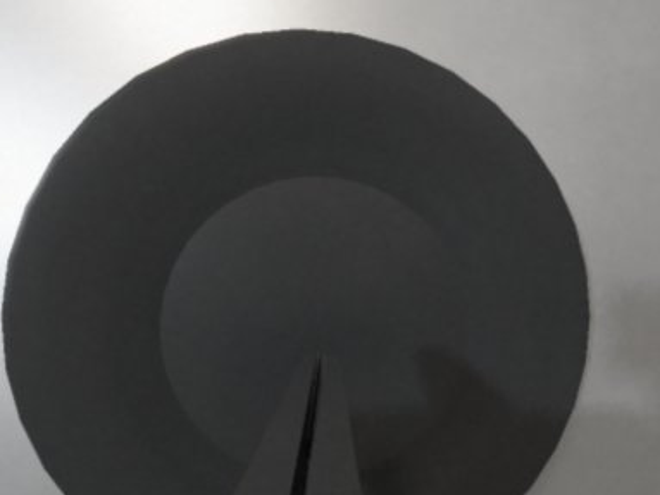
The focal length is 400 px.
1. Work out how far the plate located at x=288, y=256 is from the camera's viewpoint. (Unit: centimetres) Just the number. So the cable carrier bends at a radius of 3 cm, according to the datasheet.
17.1
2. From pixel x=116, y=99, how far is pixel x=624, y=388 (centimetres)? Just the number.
25.7
